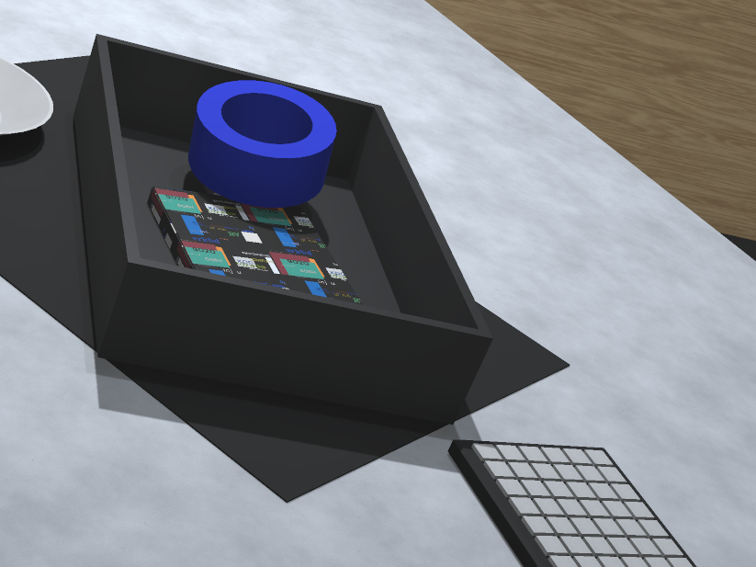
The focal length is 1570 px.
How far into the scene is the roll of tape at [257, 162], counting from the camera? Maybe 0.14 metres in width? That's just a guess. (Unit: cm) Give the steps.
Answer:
Actual size ~ 11.2 cm
Endpoints: (192, 128), (329, 159)
Size in the image = sqrt((329 - 192)**2 + (159 - 128)**2) = 140 px
Depth = focal length * actual size / size in the image = 1570 * 11.2 / 140 = 125.6 cm
